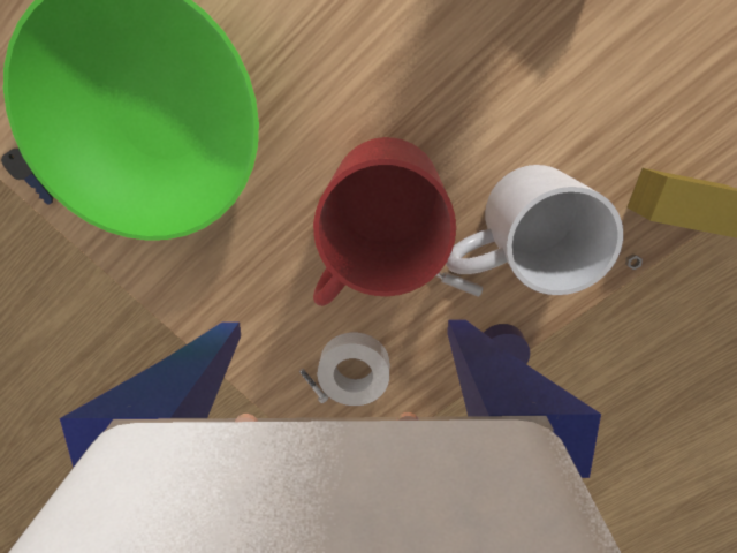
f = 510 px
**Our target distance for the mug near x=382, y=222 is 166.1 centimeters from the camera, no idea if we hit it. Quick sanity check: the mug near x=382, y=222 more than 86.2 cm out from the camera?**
Nope

